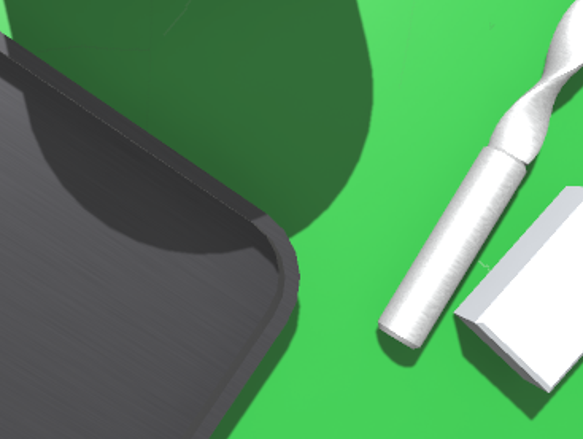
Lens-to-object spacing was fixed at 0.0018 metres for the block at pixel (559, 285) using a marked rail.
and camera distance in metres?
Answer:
About 0.206 metres, going by the photo. Is 0.0018 metres a typo?
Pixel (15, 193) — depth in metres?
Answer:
~0.199 metres
